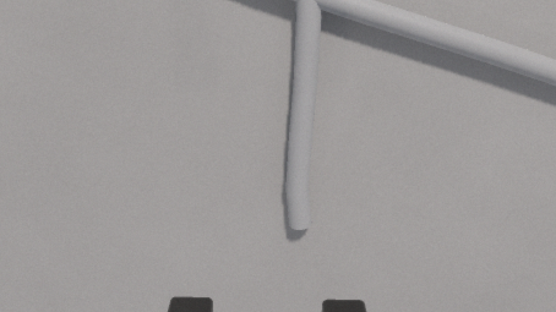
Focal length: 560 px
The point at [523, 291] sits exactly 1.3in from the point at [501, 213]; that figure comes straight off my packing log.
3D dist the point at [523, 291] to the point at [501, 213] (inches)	1.3
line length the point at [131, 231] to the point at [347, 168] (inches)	2.9
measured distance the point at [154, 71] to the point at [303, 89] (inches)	1.8
